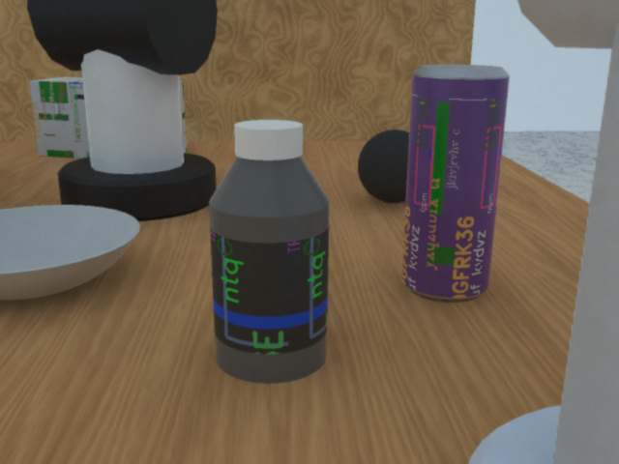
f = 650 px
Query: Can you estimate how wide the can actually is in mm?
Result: 51 mm.
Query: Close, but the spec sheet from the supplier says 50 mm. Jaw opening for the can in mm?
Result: 50 mm.
